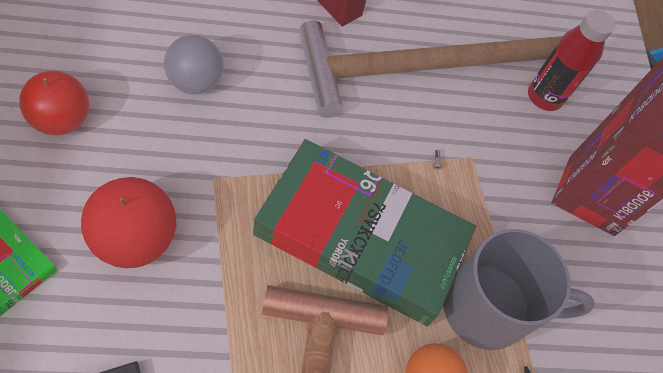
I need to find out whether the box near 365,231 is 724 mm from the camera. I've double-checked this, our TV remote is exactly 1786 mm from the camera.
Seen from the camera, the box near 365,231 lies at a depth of 601 mm.
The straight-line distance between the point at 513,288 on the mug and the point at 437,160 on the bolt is 150 mm.
